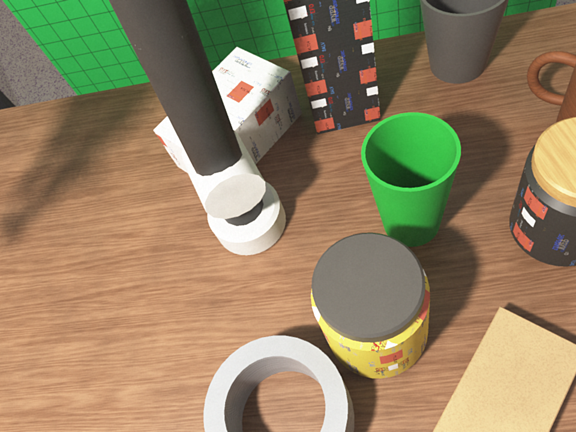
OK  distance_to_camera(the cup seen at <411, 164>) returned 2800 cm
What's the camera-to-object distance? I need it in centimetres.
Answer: About 46.2 cm, going by the photo. Is 2800 cm a typo?
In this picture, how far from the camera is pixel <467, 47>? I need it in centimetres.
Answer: 51.1 cm
